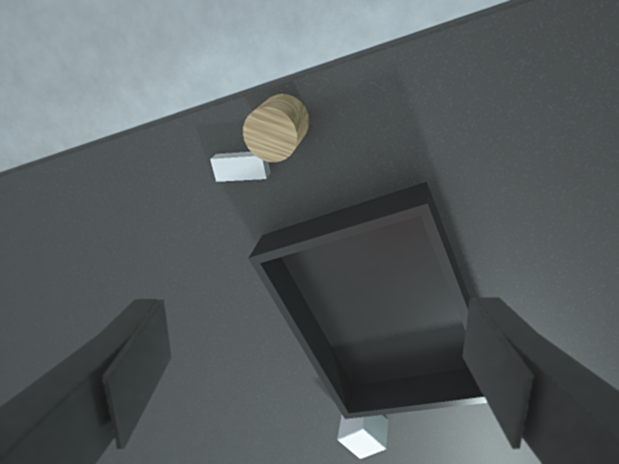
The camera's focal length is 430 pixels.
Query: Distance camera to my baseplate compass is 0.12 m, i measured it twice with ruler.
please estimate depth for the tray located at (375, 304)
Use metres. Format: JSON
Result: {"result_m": 0.41}
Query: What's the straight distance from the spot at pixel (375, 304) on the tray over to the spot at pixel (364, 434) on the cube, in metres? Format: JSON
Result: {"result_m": 0.15}
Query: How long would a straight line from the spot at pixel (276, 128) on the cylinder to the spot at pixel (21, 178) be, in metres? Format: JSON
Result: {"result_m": 0.29}
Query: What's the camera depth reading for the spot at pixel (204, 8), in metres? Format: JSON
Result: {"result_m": 1.13}
